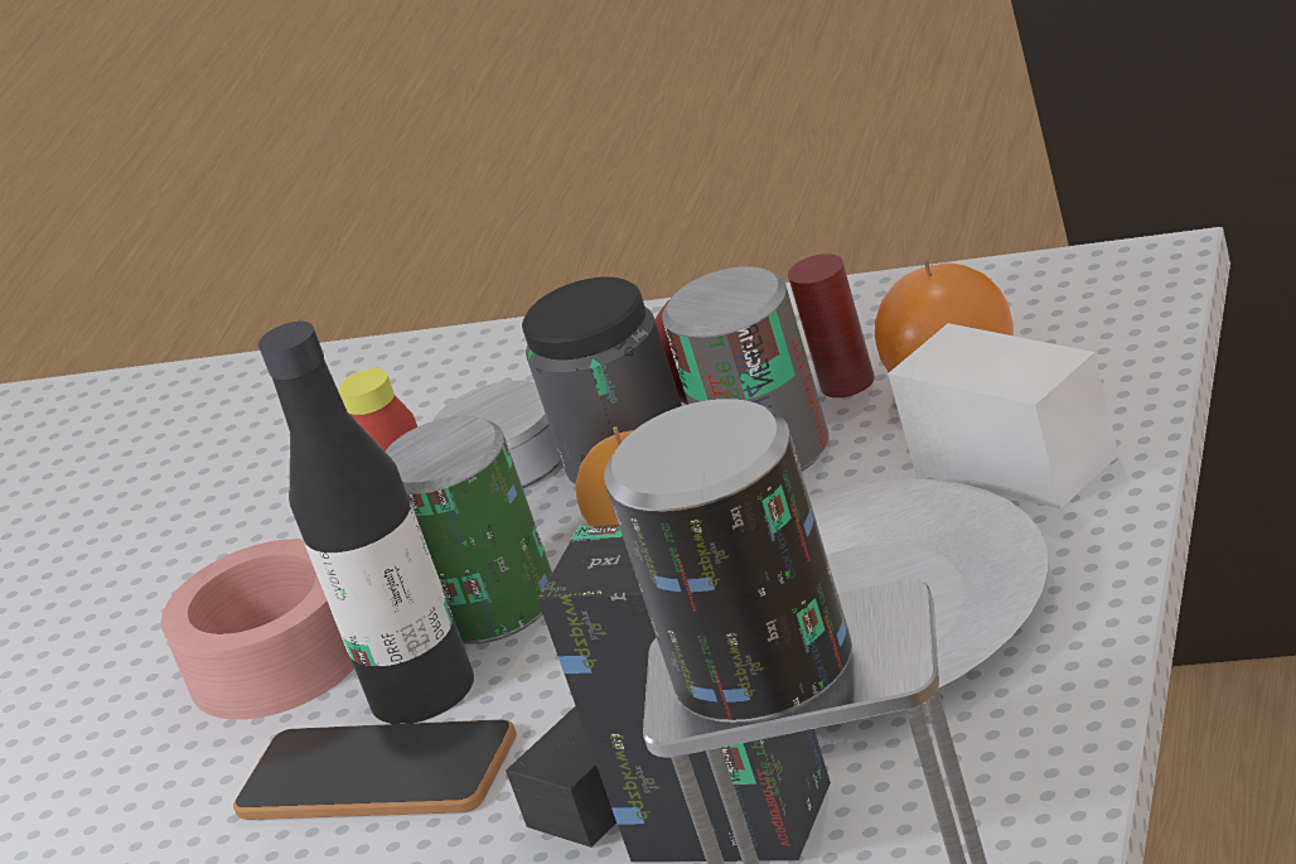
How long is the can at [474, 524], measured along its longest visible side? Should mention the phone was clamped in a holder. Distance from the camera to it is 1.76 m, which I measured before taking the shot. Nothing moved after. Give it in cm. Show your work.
Depth ~ 176.0 cm (your figure)
Edges: (435, 420), (520, 630)
Size in the image = sqrt((520 - 435)**2 + (630 - 420)**2) = 227 px
Focal length ~ 3150 px
Physical size = depth * size in the image / focal length = 176.0 * 227 / 3150 = 12.7 cm
